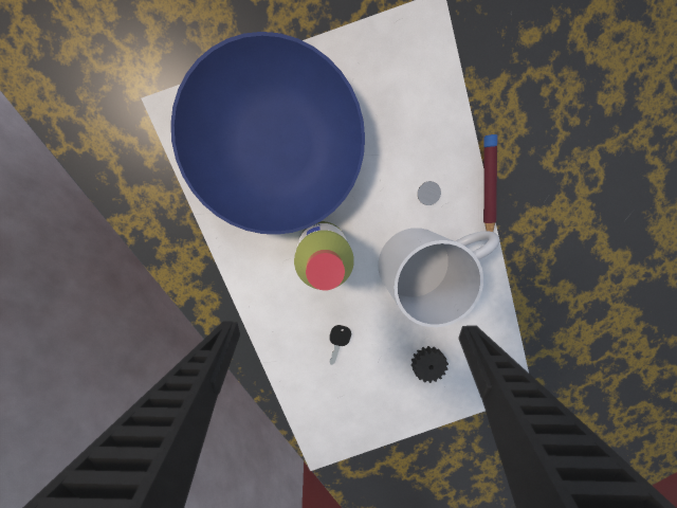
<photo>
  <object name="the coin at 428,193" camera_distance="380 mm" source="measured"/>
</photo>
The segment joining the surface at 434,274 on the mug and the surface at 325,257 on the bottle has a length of 189 mm.
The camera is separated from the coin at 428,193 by 380 mm.
